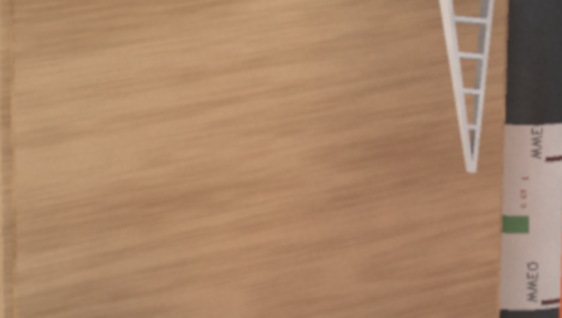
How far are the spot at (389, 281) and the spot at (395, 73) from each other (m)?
About 0.12m, straight-line.
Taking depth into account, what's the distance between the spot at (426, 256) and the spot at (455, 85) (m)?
~0.16m
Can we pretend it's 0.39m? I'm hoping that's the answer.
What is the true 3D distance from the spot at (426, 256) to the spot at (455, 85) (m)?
I'd say 0.16m.
